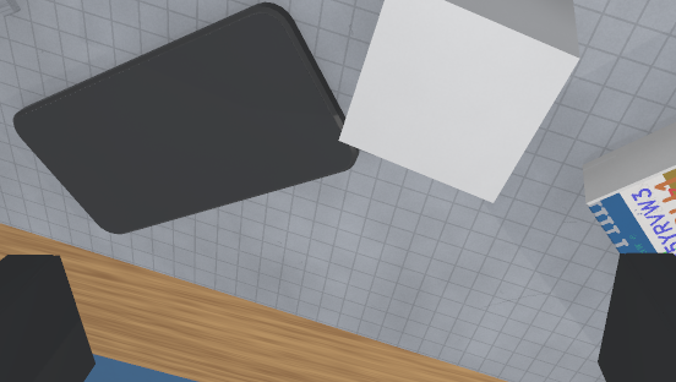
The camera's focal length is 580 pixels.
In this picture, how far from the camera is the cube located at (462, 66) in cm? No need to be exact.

17 centimeters

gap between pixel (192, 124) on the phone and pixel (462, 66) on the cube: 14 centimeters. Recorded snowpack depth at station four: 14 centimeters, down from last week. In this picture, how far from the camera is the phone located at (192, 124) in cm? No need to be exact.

26 centimeters

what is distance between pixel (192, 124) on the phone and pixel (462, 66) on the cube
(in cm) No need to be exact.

14 centimeters

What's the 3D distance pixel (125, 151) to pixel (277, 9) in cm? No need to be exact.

11 centimeters

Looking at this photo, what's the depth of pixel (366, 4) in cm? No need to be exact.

22 centimeters

